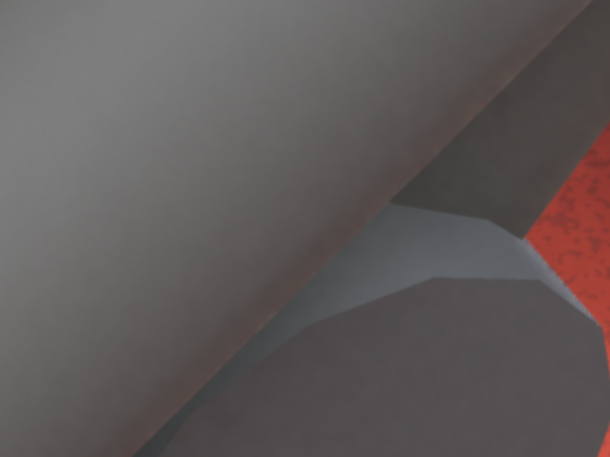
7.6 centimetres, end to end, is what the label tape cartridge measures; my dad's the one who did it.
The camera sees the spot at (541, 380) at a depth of 56.1 centimetres.
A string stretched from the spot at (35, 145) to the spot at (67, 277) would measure 1.6 centimetres.
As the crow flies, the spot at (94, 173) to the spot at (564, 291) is 14.9 centimetres.
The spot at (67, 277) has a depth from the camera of 42.3 centimetres.
